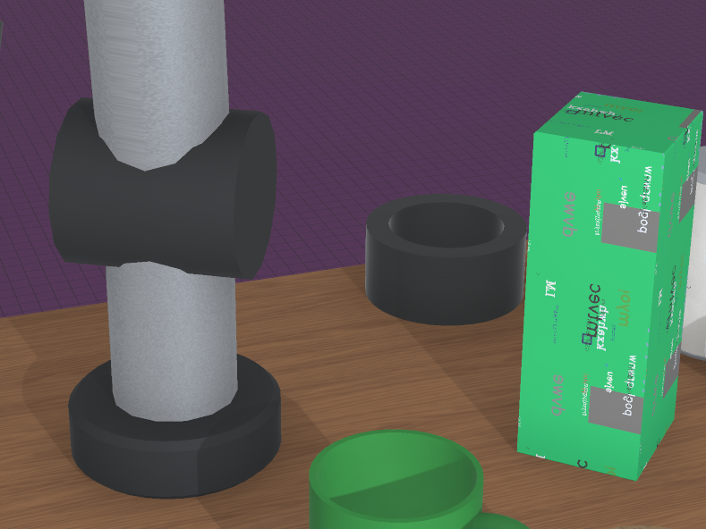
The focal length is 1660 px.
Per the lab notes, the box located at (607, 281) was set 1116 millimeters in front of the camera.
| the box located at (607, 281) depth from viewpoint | 1116 millimeters. |
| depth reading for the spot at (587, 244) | 1112 millimeters. |
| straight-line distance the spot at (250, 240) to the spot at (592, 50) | 4739 millimeters. |
